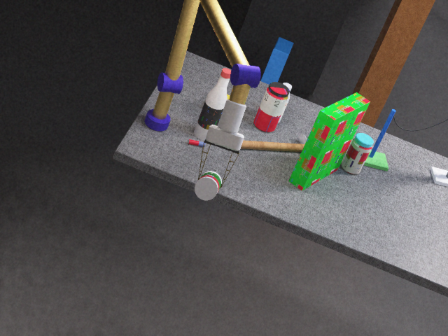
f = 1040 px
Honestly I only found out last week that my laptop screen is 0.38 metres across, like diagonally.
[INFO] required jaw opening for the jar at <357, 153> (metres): 0.06
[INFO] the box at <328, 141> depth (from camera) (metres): 2.97
